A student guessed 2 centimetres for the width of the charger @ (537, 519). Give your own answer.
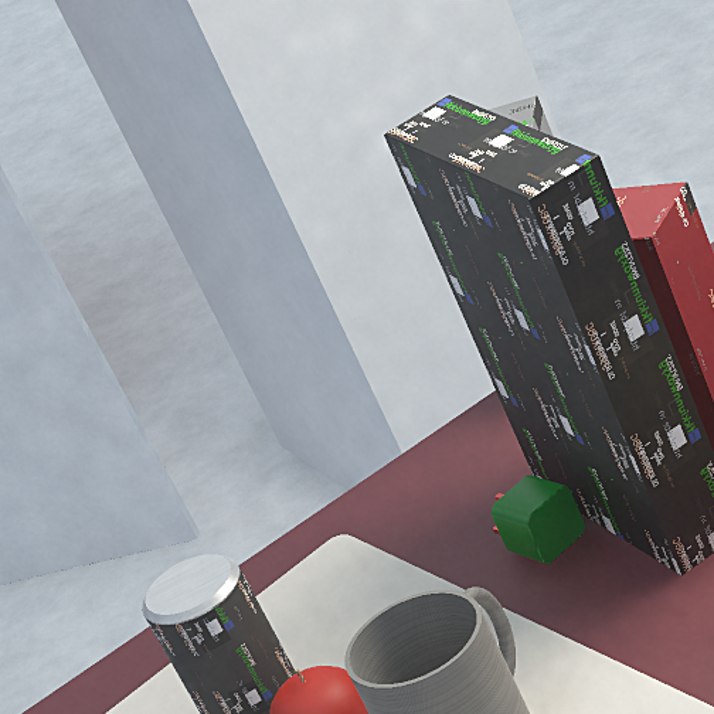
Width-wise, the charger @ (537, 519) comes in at 6 centimetres.
